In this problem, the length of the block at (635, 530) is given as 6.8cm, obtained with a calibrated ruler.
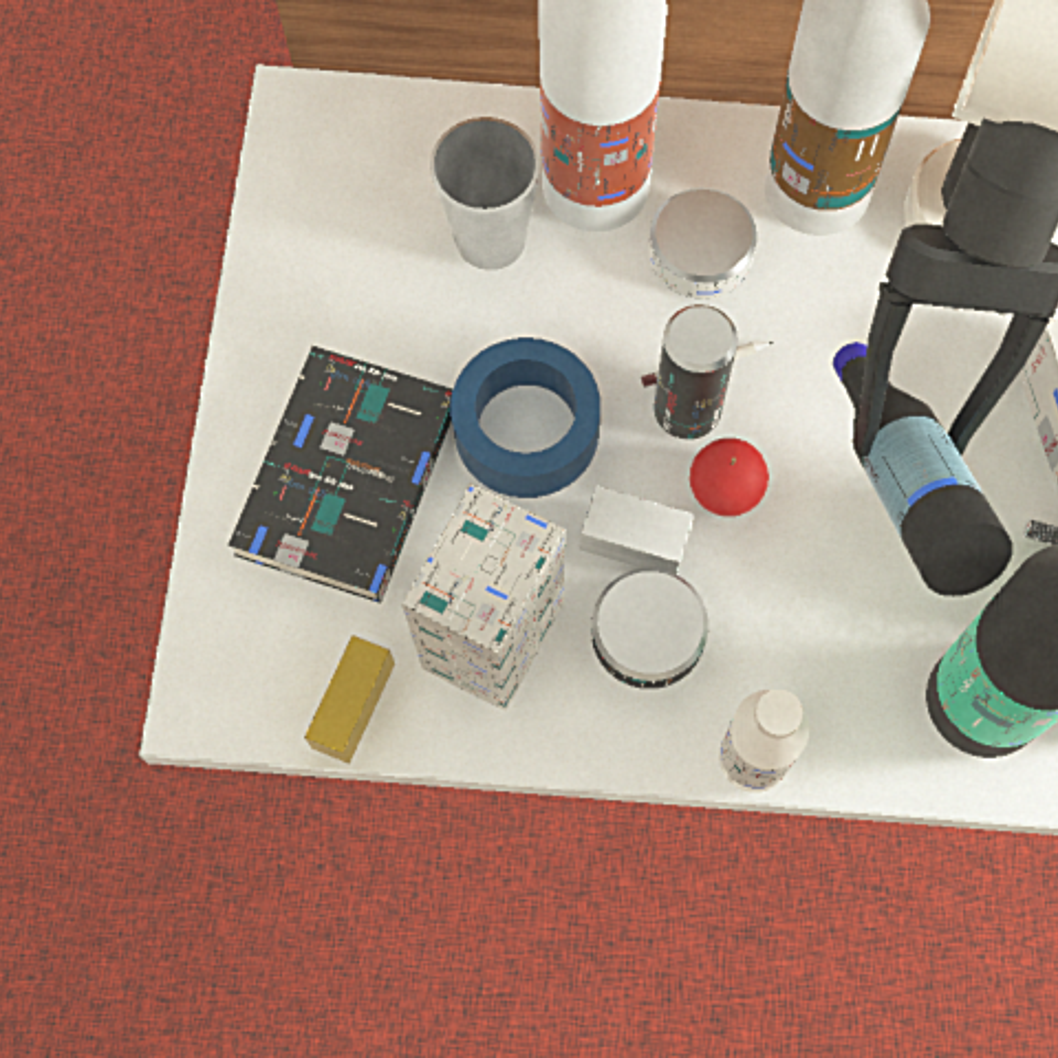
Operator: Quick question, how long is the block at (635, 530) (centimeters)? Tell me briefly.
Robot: 6.8cm end to end.
